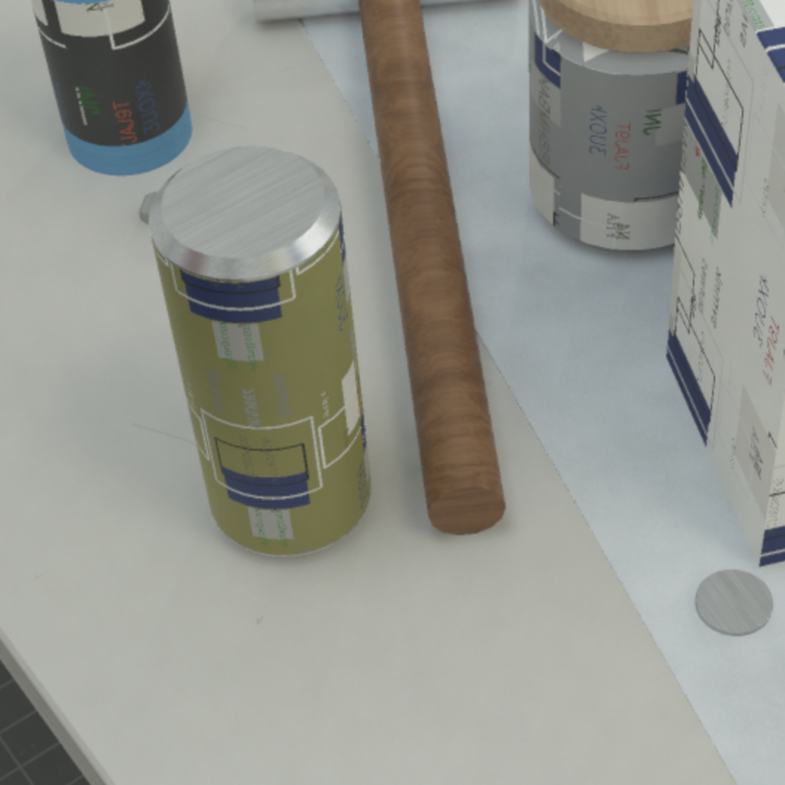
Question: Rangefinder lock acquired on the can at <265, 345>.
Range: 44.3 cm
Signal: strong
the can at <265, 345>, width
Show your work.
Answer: Depth = 44.3 cm (your figure)
Endpoints: (180, 368), (354, 334)
Size in the image = sqrt((354 - 180)**2 + (368 - 334)**2) = 177 px
Focal length ~ 1880 px
Physical size = depth * size in the image / focal length = 44.3 * 177 / 1880 = 4.2 cm
